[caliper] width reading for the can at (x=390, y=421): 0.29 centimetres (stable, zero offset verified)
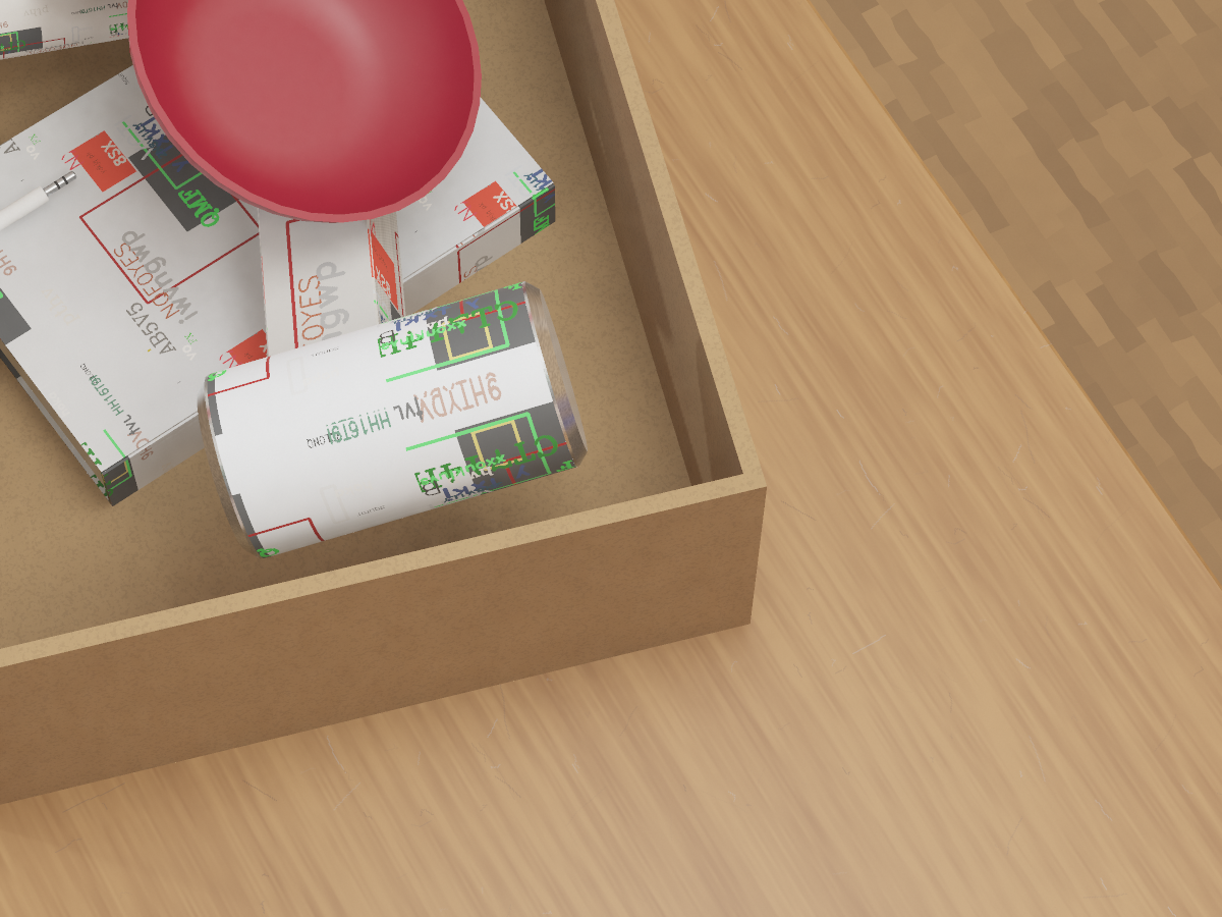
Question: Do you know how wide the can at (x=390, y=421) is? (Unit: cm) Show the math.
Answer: 0.29 centimetres can't be right, so I'll go by the picture.
Depth: about 113.1 cm
Edge pixels: (362, 329), (416, 512)
Size in pixels = sqrt((416 - 362)^2 + (512 - 329)^2) = 191 px
Focal length: about 3330 px
True size = depth * size in pixels / focal length = 113.1 * 191 / 3330 = 6.5 cm
